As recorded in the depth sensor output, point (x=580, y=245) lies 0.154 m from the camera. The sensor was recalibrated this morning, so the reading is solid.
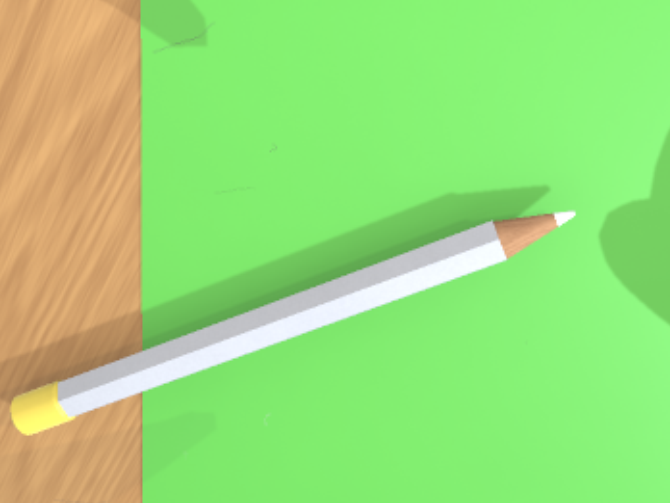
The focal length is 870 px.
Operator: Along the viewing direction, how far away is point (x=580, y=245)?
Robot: 0.154 m.
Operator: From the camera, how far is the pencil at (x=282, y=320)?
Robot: 0.154 m.
